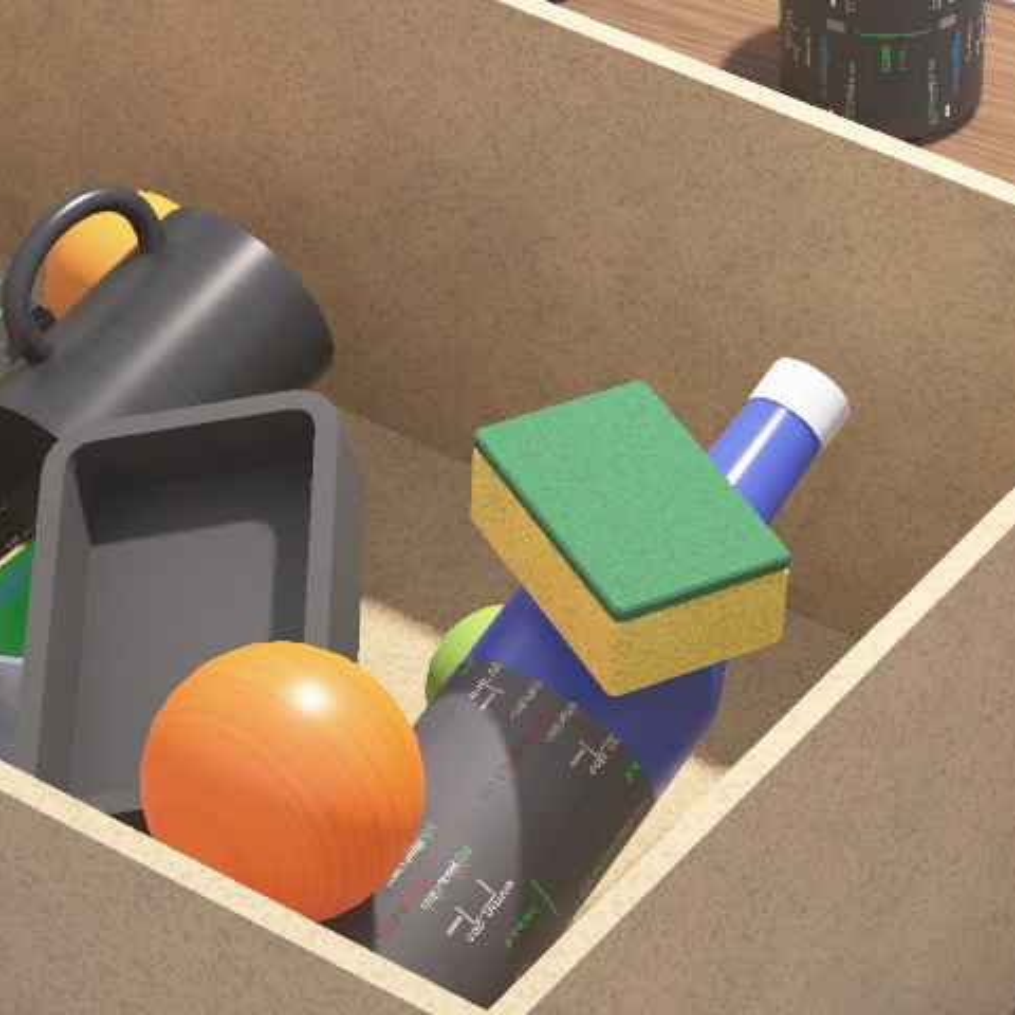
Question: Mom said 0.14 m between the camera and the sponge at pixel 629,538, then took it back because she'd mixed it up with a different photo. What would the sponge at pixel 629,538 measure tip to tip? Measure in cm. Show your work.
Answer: Depth ≈ 136.7 cm
Edge pixels: (534, 412), (726, 659)
Apparent size = √((726 − 534)² + (659 − 412)²) = 313 px
Focal length ≈ 4430 px
Physical size = depth × apparent size ÷ focal length = 136.7 × 313 ÷ 4430 = 9.7 cm
